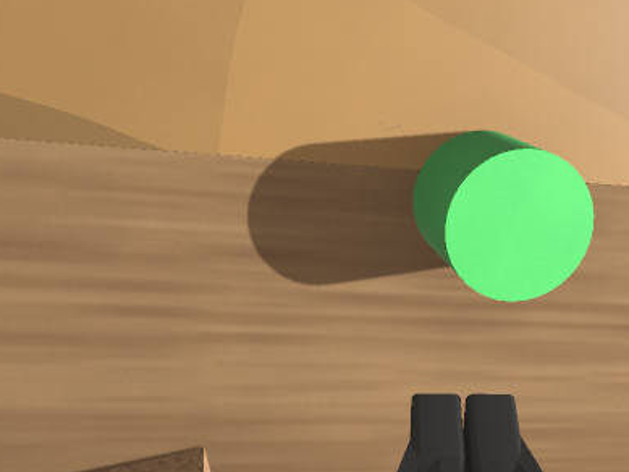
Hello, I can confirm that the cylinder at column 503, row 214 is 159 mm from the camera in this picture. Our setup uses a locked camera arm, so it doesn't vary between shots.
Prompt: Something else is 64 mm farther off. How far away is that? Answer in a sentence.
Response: It works out to 223 mm.

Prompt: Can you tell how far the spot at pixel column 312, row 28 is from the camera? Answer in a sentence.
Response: That's 173 mm.

